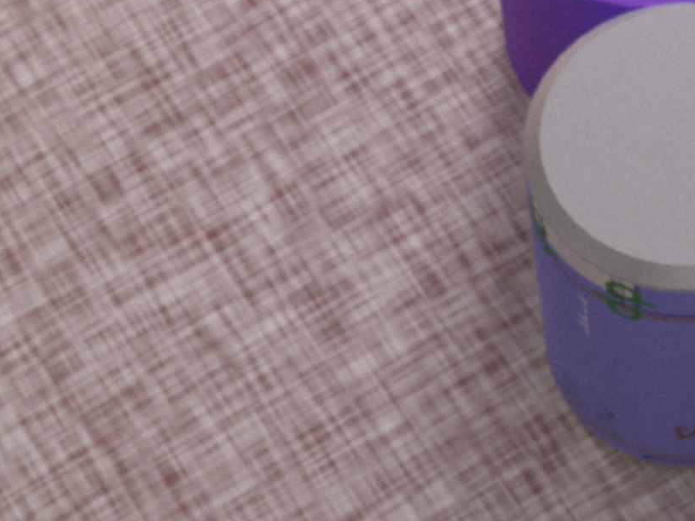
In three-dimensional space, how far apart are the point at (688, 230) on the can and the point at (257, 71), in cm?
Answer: It comes to 19cm.
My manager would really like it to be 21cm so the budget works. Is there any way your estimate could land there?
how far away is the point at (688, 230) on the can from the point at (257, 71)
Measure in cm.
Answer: Roughly 19cm in a straight line.
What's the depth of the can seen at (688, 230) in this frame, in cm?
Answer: The depth is 66cm.
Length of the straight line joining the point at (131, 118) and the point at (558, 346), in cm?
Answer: Looks like 15cm.
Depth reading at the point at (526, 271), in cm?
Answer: It's 78cm away.
